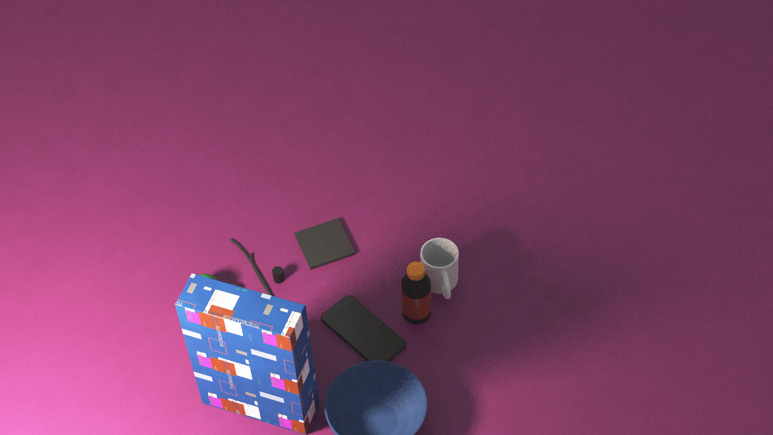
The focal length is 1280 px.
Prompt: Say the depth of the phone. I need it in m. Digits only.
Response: 2.2

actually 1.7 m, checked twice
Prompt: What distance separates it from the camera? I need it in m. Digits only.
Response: 1.7

